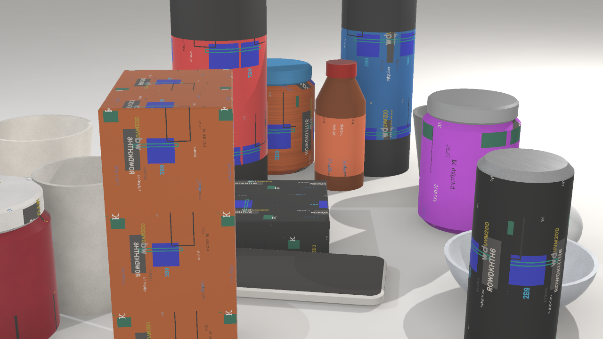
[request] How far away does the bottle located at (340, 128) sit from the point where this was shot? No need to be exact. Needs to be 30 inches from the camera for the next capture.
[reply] approx. 31 inches
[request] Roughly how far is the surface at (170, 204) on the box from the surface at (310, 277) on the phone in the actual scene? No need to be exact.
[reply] approx. 8 inches
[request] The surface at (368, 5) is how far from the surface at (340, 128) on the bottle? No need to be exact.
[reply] approx. 5 inches
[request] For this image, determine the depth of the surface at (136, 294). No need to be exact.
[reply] approx. 17 inches
